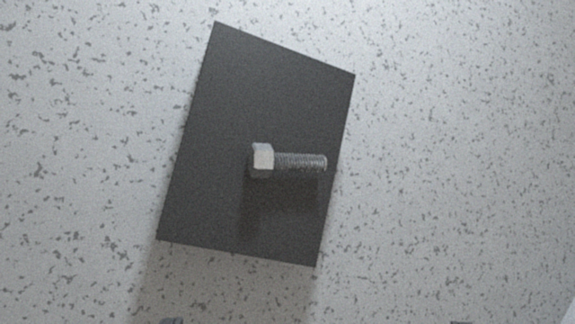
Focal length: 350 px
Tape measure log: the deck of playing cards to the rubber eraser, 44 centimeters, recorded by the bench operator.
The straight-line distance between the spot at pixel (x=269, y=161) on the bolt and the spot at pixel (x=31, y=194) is 25 centimeters.
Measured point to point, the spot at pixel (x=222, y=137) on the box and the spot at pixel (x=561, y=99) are 64 centimeters apart.
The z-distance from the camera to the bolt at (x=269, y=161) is 35 centimeters.
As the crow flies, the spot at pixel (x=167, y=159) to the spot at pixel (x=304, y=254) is 19 centimeters.
